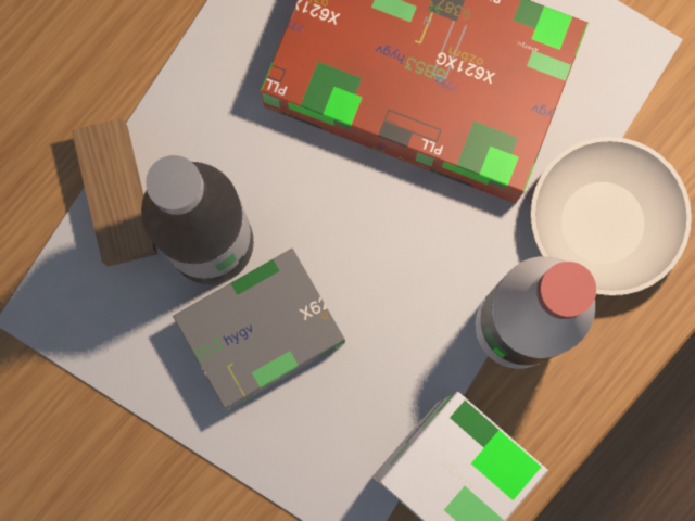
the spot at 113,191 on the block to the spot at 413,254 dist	8.3 in
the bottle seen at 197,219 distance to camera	33.6 in
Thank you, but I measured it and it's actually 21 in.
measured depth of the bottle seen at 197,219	21 in
